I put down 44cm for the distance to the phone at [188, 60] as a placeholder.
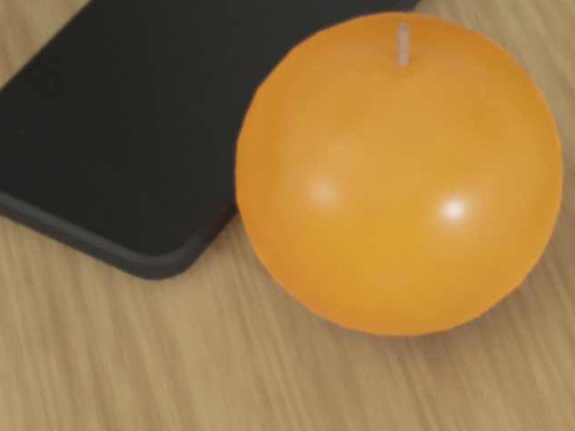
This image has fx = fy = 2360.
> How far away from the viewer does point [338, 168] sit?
Approximately 50.1cm.
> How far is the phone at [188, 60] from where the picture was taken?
Approximately 59.9cm.
